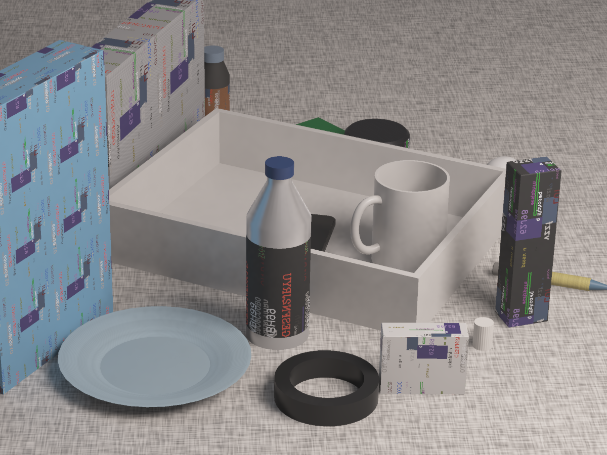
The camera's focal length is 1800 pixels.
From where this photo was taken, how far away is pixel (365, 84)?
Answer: 2.57 m
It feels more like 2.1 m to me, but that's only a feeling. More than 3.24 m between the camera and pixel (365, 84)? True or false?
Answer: false
